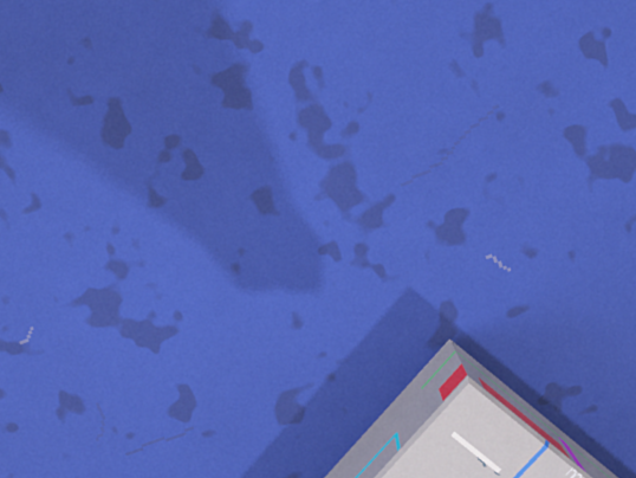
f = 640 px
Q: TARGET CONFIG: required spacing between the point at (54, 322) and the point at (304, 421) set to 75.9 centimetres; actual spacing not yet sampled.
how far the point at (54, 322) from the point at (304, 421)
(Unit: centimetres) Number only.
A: 5.9
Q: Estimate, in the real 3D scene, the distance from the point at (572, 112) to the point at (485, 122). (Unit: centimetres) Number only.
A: 1.8
